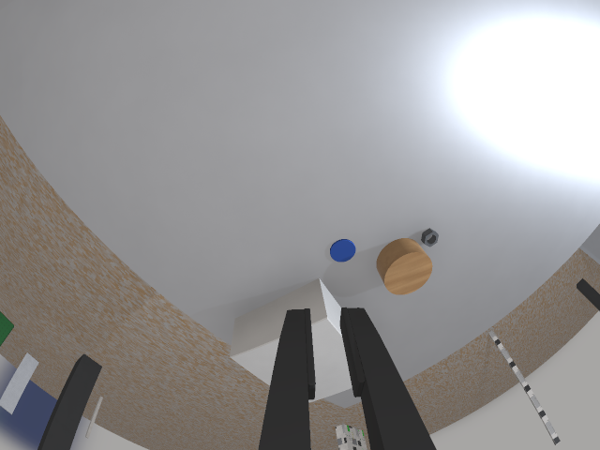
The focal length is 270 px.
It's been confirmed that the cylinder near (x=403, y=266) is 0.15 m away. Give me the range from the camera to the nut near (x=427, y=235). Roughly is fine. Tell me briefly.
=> Depth: 0.16 m.
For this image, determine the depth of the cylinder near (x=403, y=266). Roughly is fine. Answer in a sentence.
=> The stated value is 0.15 m.
